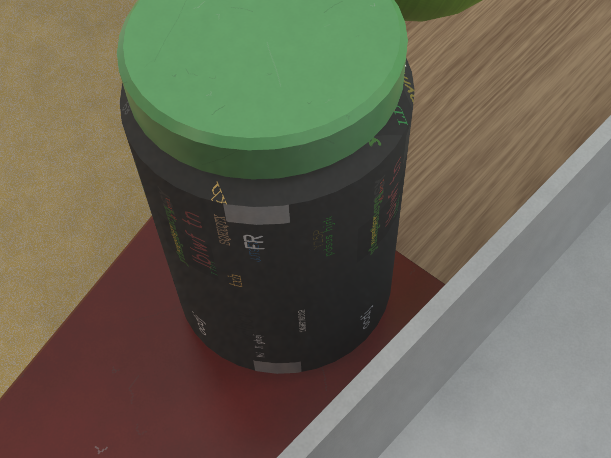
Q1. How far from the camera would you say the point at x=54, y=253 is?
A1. About 111.2 centimetres.

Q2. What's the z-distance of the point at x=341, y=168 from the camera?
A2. About 20.1 centimetres.

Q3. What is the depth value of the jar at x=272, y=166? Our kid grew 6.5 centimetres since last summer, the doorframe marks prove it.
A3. About 19.1 centimetres.

